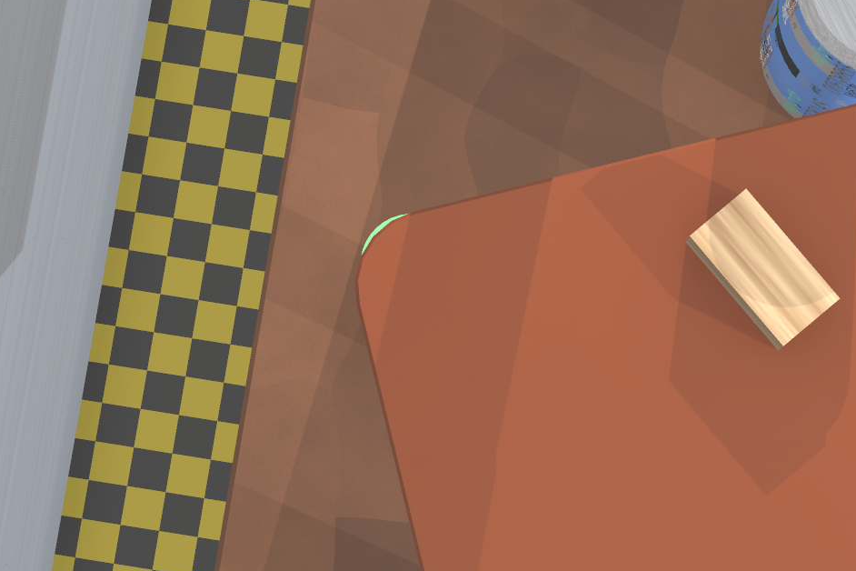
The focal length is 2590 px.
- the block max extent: 0.041 m
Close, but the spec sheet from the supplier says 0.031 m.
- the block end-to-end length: 0.031 m
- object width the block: 0.017 m
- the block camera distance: 0.561 m
